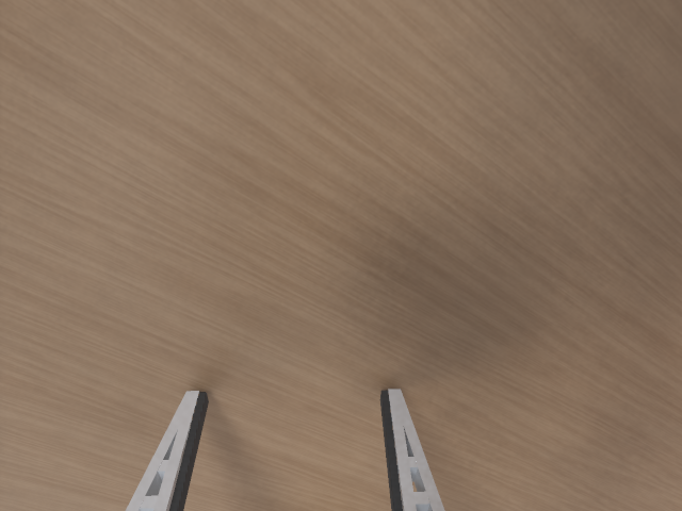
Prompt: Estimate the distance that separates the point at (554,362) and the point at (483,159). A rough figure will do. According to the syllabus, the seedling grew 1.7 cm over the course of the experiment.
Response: 7 cm

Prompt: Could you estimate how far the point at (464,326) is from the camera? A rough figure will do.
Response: 13 cm

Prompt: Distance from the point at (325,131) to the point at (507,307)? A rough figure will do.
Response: 7 cm

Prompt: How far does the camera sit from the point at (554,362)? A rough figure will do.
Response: 14 cm

